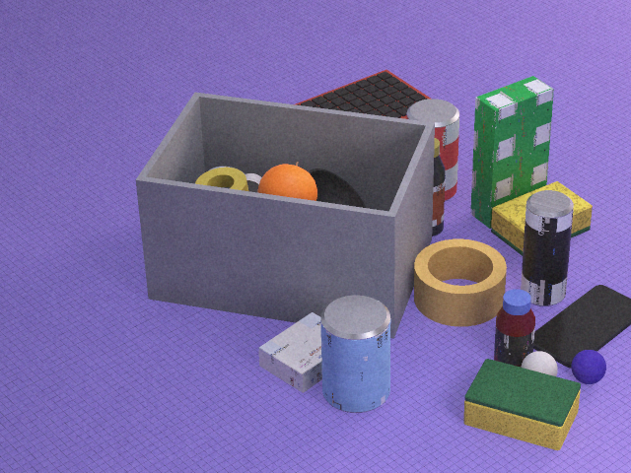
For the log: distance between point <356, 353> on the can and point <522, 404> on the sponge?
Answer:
Just about 18 cm.
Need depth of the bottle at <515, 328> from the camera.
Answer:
Roughly 171 cm from the viewpoint.
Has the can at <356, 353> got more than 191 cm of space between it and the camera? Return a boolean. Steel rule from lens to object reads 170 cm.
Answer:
false
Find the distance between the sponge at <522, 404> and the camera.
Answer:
The depth is 170 cm.
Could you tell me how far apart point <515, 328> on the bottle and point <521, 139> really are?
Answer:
32 cm
